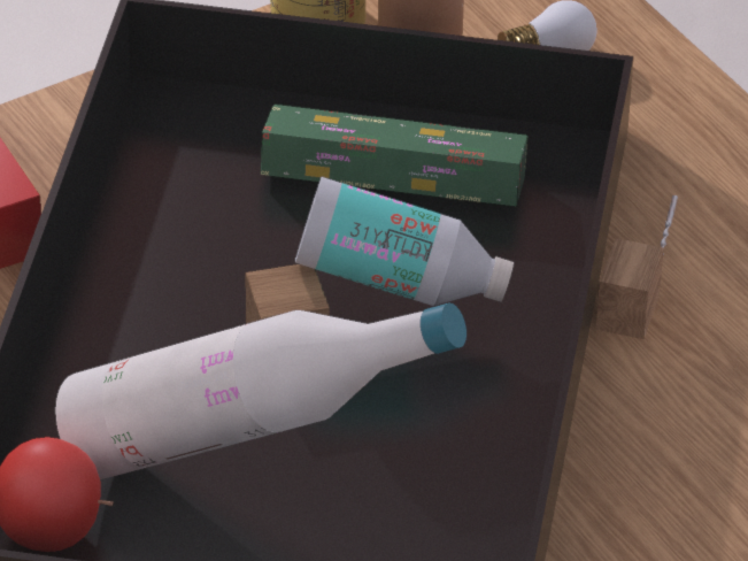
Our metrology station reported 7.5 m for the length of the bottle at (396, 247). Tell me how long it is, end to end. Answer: Roughly 0.15 m. The 7.5 m figure must have the wrong number or unit.
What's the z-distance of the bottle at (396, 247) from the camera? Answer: 2.65 m
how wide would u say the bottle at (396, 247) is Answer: 0.06 m
